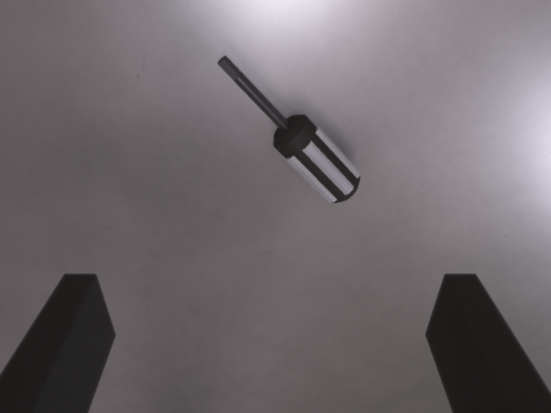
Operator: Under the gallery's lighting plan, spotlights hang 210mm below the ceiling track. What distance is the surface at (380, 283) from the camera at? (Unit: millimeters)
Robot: 285mm
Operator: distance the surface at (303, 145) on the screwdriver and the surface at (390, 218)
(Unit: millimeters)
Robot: 83mm
